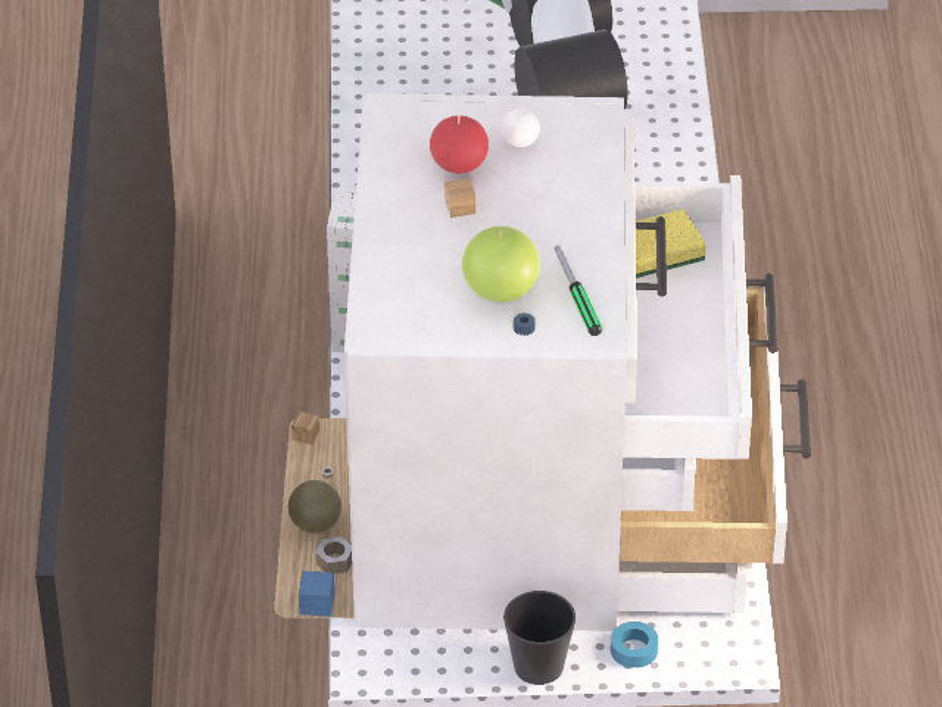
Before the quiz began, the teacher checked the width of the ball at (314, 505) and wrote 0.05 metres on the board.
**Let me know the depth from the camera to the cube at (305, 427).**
3.51 metres

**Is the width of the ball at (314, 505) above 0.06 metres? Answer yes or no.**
no

